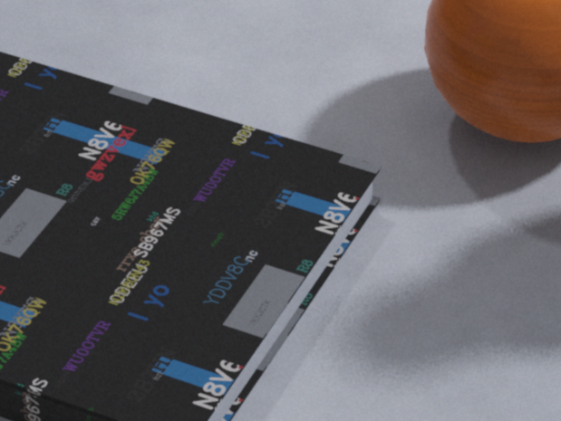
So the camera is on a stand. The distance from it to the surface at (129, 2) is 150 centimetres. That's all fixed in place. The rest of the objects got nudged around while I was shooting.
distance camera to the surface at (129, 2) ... 150 centimetres.
